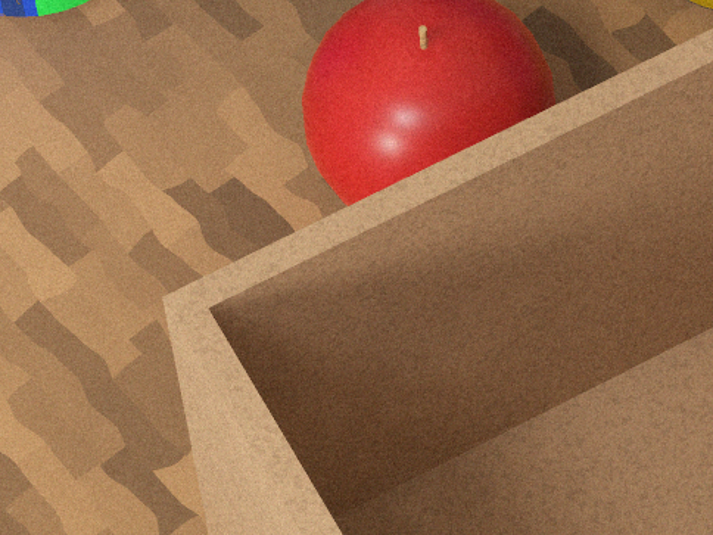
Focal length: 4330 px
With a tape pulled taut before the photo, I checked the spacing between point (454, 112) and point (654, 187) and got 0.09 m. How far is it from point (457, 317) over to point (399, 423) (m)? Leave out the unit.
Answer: 0.05
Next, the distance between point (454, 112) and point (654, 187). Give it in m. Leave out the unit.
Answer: 0.09
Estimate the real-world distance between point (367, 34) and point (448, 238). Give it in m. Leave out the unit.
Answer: 0.14
